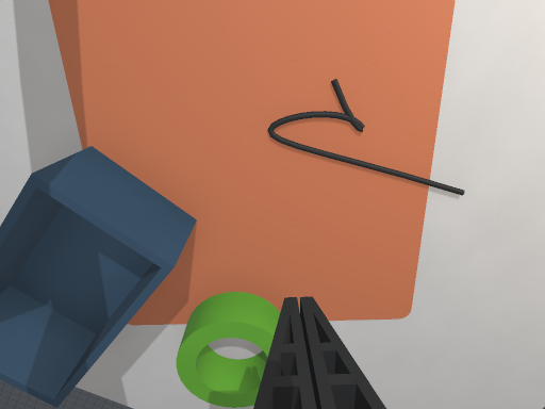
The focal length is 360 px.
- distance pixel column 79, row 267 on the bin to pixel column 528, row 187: 0.458 m
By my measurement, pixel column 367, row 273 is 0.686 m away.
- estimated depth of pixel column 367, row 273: 0.686 m
